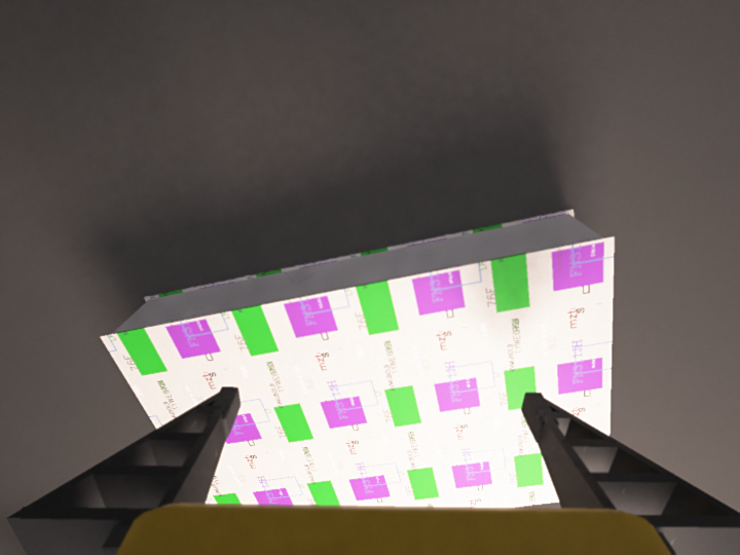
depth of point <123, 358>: 174 millimeters
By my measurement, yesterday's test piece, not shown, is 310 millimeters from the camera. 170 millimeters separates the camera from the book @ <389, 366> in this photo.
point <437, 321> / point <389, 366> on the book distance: 29 millimeters
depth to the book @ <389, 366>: 170 millimeters
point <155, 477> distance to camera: 108 millimeters
